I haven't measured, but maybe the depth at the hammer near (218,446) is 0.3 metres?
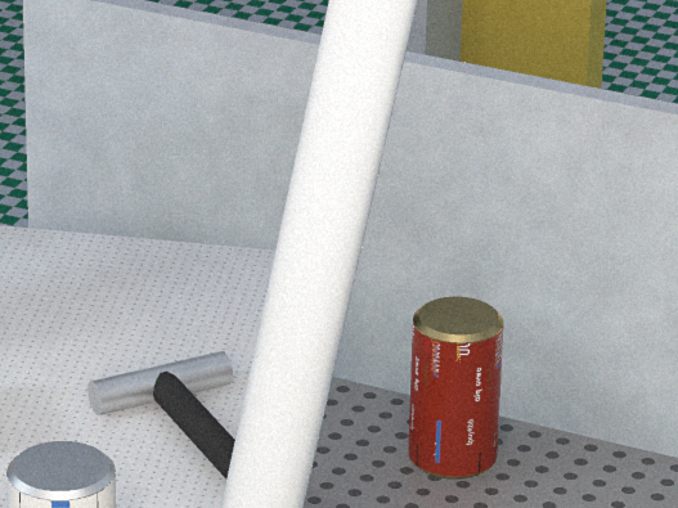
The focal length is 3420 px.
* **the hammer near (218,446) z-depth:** 2.5 metres
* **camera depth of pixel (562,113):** 2.8 metres
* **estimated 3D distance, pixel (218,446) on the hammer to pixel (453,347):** 0.2 metres
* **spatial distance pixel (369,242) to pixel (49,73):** 0.3 metres
